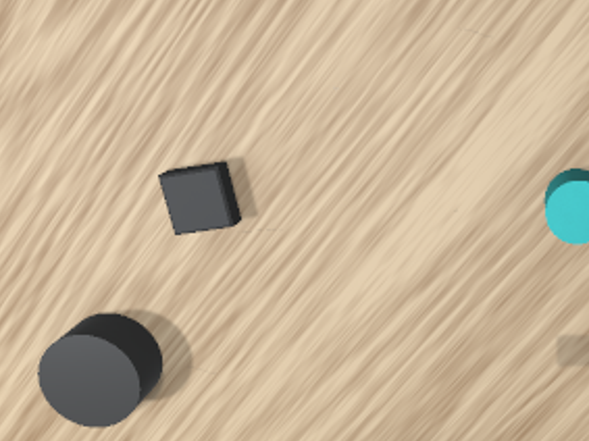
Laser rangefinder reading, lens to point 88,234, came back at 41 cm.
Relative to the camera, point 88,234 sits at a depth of 41 cm.
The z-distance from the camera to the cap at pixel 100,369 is 39.6 cm.
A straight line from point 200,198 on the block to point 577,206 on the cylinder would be 14.5 cm long.
